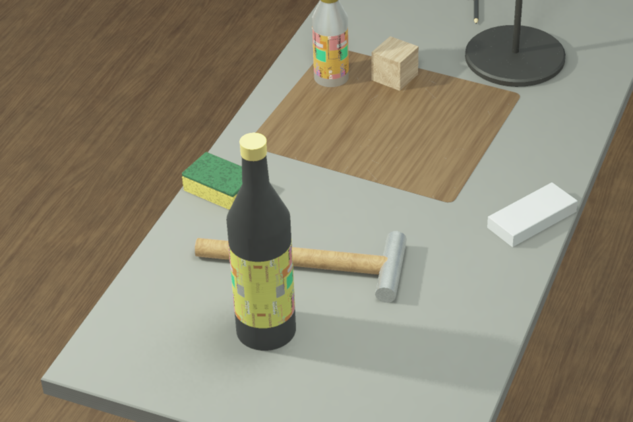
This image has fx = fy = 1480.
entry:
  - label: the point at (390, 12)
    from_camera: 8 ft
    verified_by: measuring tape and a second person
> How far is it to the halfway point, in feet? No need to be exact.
4 ft
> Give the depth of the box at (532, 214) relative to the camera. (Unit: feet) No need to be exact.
7 ft
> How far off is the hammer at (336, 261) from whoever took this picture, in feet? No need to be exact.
6 ft
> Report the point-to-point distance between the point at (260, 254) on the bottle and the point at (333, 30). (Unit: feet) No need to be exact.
2 ft
